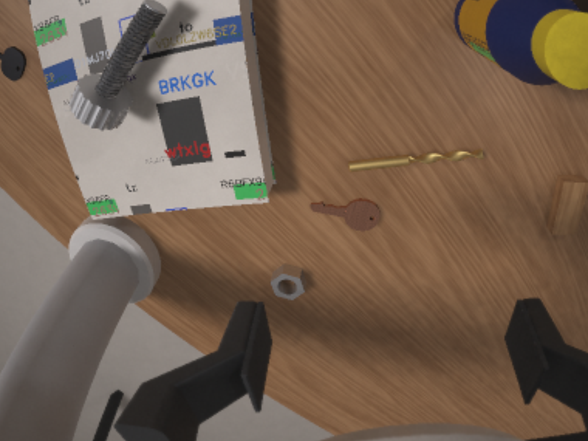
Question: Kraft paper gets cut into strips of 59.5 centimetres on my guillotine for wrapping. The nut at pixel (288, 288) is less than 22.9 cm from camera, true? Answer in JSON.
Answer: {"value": false}

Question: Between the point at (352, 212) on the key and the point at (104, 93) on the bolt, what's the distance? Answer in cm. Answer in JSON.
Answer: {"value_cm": 19}

